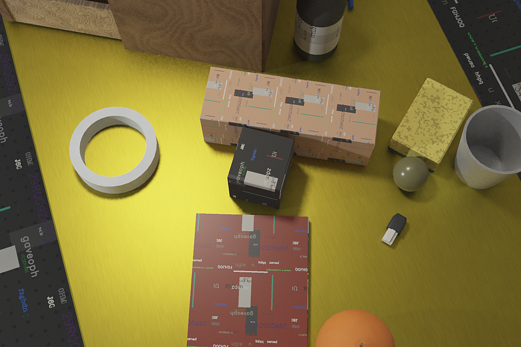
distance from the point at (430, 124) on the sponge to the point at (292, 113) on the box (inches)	6.4
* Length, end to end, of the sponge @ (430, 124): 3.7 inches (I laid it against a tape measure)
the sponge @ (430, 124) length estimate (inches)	3.7
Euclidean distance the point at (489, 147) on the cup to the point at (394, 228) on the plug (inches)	6.1
